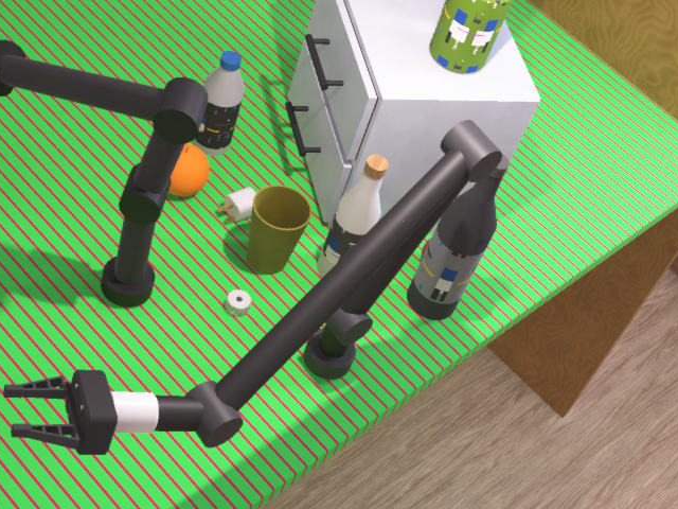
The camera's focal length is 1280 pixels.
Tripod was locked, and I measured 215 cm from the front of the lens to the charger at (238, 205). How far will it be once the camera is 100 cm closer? It works out to 115 cm.
